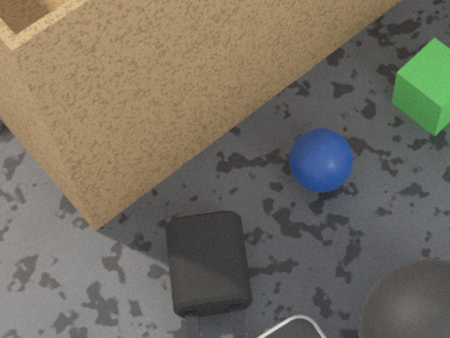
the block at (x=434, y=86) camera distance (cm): 51
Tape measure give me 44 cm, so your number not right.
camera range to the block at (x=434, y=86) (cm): 44
